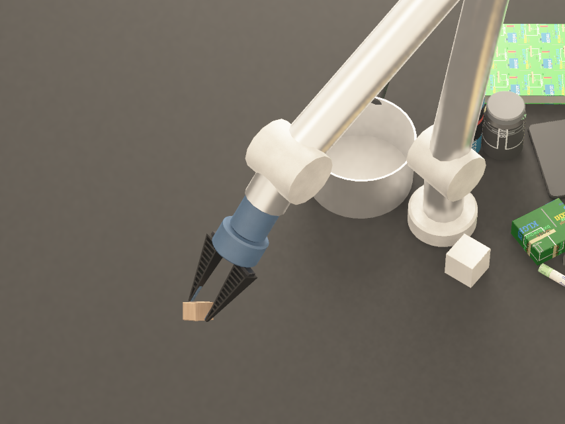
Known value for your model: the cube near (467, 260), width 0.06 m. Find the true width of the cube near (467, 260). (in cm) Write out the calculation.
Physical size ≈ 6.0 cm, as given
So the width is 6.0 cm.
